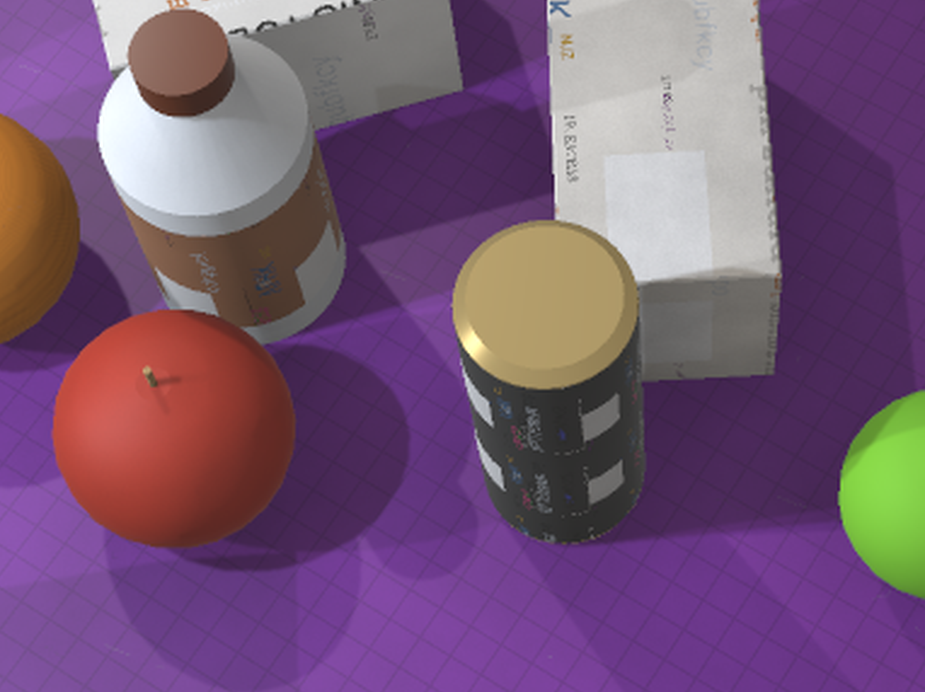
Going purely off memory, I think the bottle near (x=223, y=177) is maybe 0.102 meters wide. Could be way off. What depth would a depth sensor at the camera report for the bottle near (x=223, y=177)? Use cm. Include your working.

Physical size ≈ 6.2 cm
Endpoints: (129, 215), (314, 136)
Size in pixels = √((314 - 129)² + (215 - 136)²) = 201 px
Focal length ≈ 2480 px
Distance = focal length · physical size / size in pixels = 2480 · 6.2 / 201 = 76.5 cm
